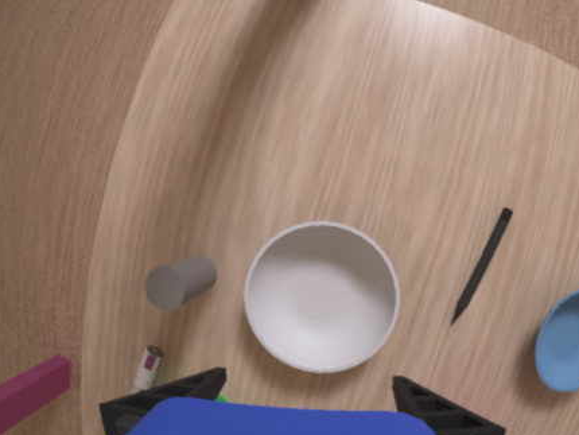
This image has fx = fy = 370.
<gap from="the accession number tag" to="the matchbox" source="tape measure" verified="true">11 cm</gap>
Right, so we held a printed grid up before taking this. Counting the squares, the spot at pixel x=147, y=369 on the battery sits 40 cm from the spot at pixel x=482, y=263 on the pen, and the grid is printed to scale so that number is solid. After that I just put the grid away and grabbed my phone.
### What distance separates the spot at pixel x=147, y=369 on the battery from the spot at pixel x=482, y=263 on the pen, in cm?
40 cm.

